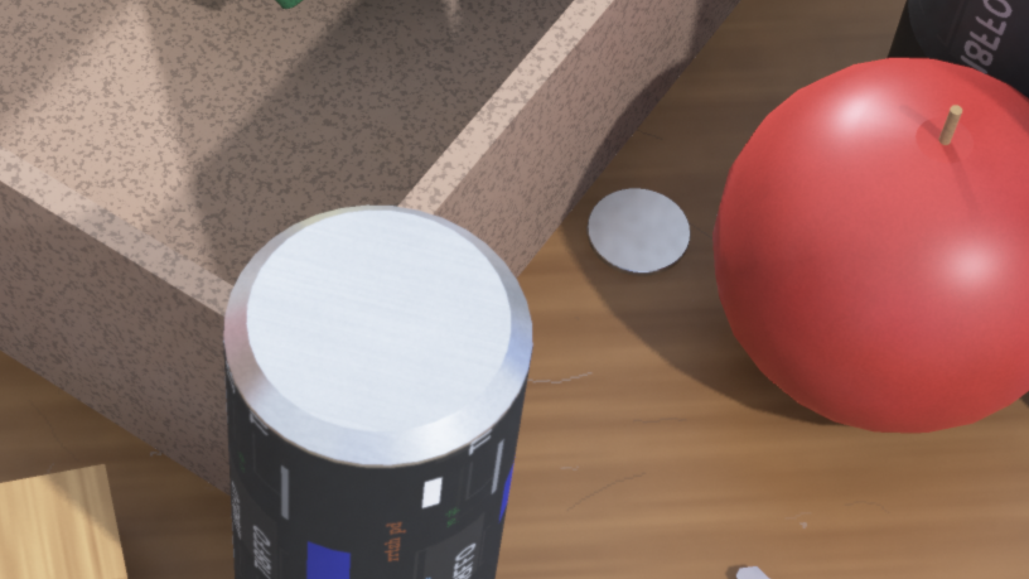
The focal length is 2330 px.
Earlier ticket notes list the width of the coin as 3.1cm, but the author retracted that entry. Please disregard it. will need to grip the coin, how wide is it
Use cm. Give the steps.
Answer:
Depth ≈ 56.7 cm
Edge pixels: (587, 225), (688, 239)
Size in the image = sqrt((688 - 587)^2 + (239 - 225)^2) = 102 px
Physical size = depth * size in the image / focal length = 56.7 * 102 / 2330 = 2.5 cm
